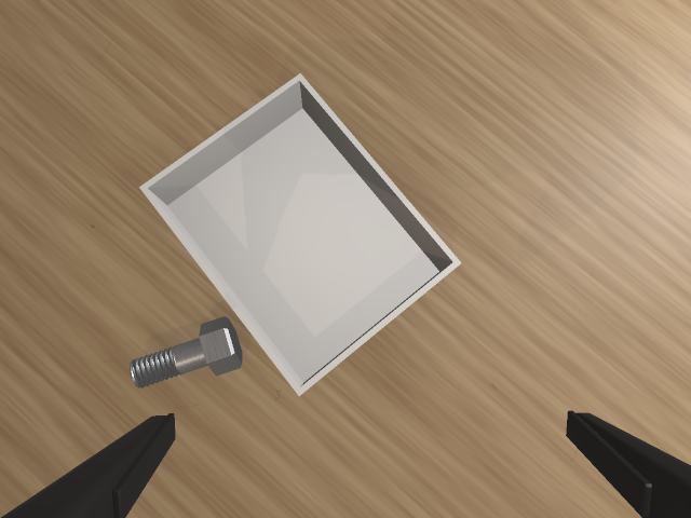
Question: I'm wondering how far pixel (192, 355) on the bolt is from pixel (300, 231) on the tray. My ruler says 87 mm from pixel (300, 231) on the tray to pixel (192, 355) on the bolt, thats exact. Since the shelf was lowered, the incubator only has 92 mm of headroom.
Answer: 87 mm

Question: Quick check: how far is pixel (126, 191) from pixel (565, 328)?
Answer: 259 mm

